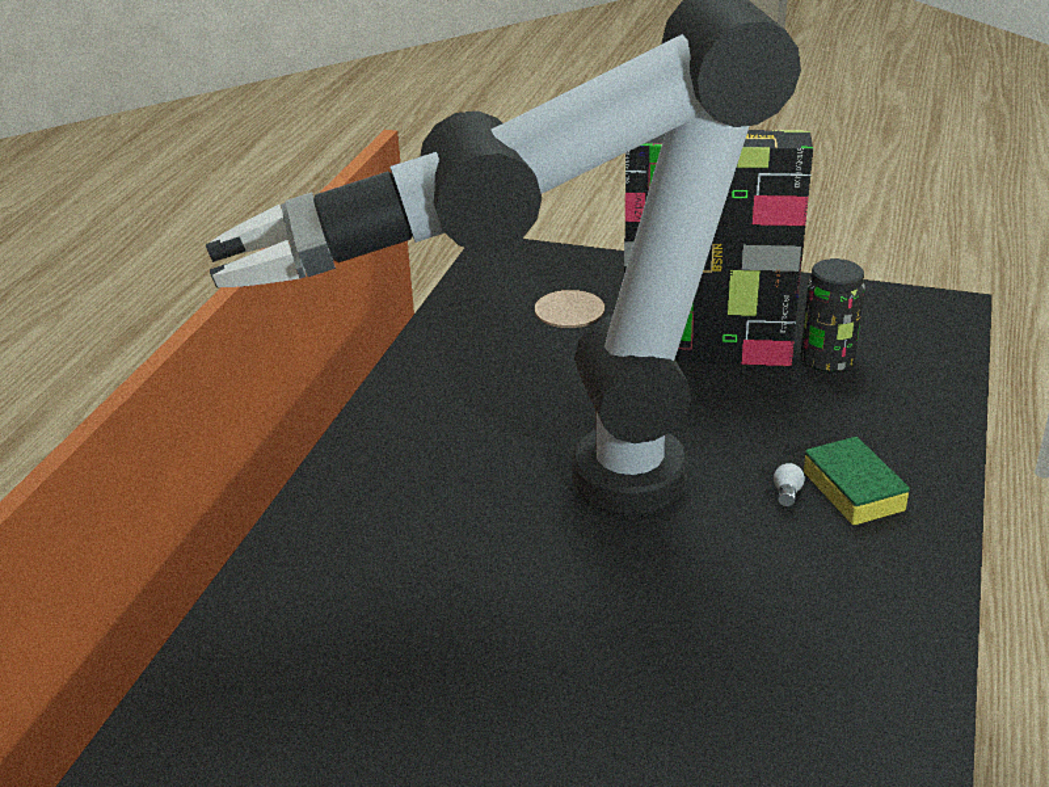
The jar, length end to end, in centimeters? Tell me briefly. Approximately 13cm.
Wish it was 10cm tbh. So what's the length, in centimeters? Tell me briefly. Approximately 13cm.
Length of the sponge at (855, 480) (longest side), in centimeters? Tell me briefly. About 10cm, I think.
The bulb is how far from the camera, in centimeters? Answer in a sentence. I'd estimate 130cm.
